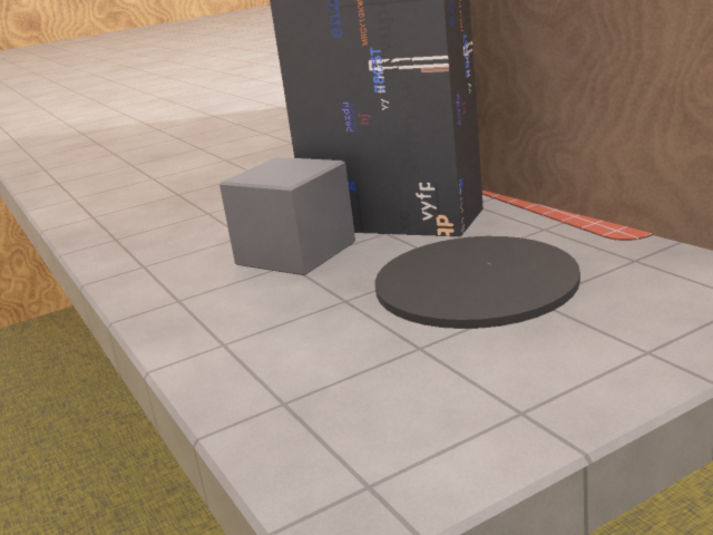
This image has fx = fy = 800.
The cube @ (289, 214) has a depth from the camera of 367 millimeters.
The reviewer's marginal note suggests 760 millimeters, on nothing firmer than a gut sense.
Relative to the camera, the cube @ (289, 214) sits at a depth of 367 millimeters.
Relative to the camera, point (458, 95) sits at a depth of 382 millimeters.
